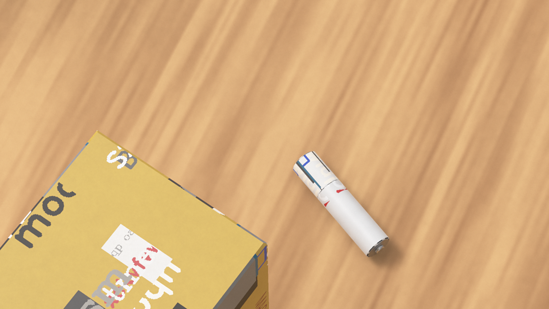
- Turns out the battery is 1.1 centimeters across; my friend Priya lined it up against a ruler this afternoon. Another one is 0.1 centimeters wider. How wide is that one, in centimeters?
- 1.2 centimeters.
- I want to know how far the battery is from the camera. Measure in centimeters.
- About 78.8 centimeters.
